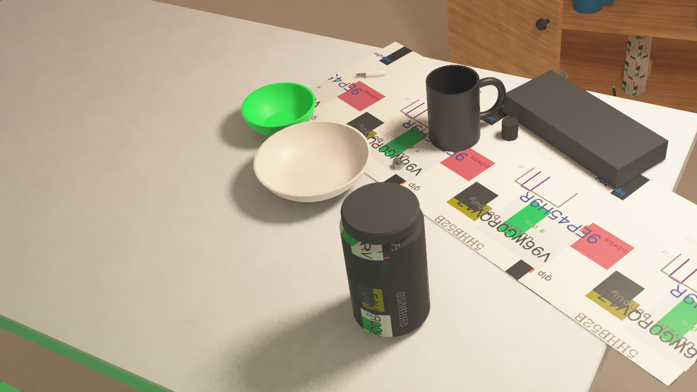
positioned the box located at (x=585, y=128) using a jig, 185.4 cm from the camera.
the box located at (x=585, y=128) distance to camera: 185.4 cm
